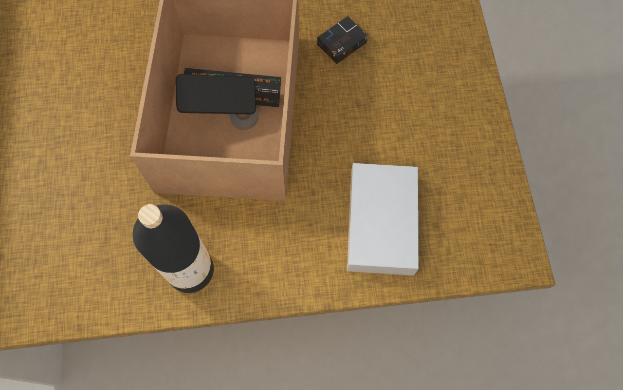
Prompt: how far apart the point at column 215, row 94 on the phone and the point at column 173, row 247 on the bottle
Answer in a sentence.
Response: I'd say 38.6 cm.

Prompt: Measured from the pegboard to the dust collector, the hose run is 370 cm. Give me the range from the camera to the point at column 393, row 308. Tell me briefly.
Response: Somewhere near 171.4 cm.

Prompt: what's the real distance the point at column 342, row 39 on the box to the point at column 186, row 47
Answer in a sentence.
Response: The distance is about 33.9 cm.

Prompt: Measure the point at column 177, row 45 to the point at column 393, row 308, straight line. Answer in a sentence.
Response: My estimate is 95.3 cm.

